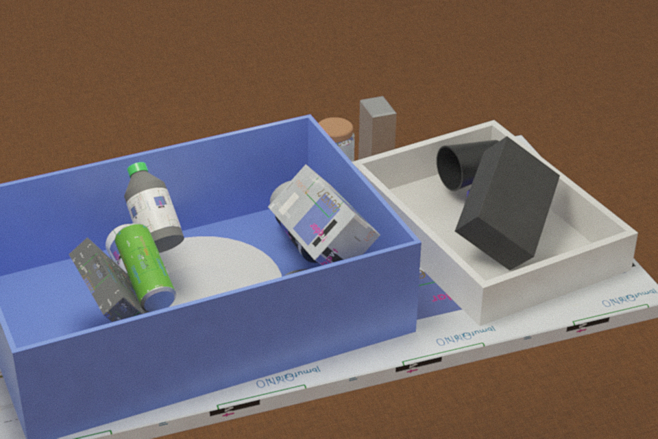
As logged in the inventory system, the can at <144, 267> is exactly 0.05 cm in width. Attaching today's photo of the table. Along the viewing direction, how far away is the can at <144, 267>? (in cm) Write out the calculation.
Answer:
0.05 cm can't be right, so I'll go by the picture.
Actual size ~ 5.1 cm
Edge pixels: (128, 274), (162, 260)
Size in the image = sqrt((162 - 128)**2 + (274 - 260)**2) = 37 px
Focal length ~ 1280 px
Distance from the camera = focal length * actual size / size in the image = 1280 * 5.1 / 37 = 176.4 cm
